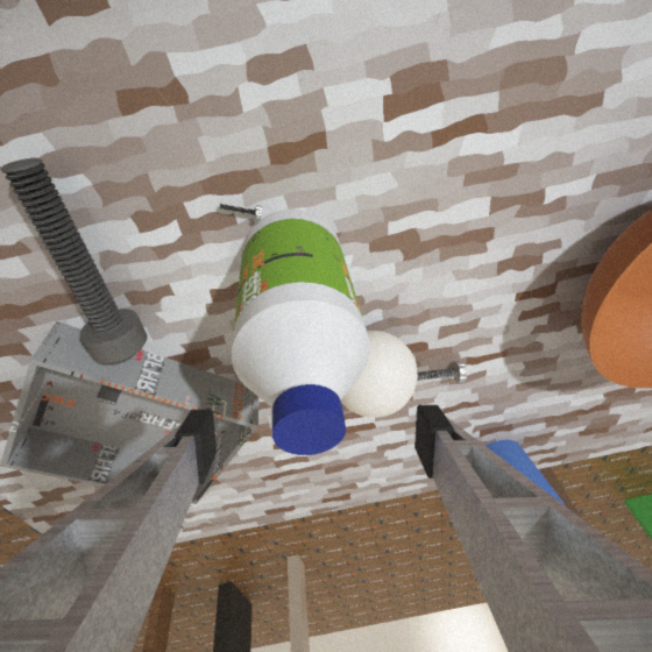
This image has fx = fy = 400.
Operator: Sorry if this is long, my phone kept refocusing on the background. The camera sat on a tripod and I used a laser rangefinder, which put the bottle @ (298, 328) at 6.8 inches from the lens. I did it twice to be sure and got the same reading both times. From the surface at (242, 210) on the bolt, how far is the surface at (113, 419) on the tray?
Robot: 9.1 inches.
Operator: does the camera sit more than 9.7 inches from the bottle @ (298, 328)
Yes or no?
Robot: No.
